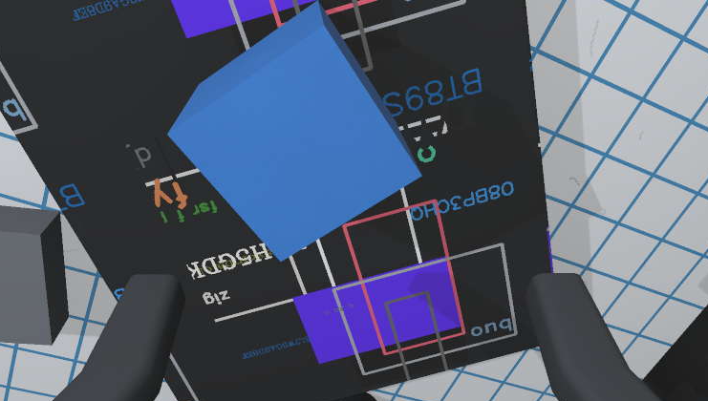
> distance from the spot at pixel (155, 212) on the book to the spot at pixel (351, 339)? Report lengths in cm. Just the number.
7.5
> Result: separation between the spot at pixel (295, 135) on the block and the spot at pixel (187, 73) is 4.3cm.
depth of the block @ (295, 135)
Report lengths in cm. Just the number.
9.8
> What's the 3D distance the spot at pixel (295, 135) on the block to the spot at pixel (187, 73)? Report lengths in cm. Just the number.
4.3
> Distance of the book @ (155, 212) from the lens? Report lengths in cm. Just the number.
14.1
